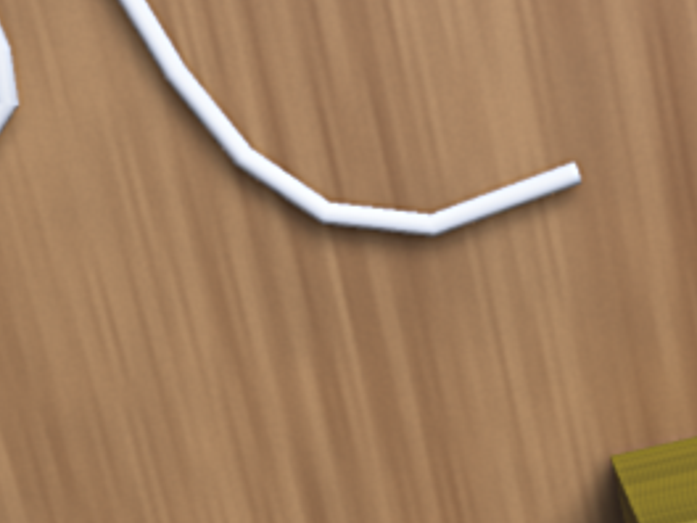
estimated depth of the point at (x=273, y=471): 241 millimeters.
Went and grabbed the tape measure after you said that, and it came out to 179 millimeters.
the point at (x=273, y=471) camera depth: 179 millimeters.
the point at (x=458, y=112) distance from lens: 167 millimeters.
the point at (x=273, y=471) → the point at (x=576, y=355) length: 45 millimeters.
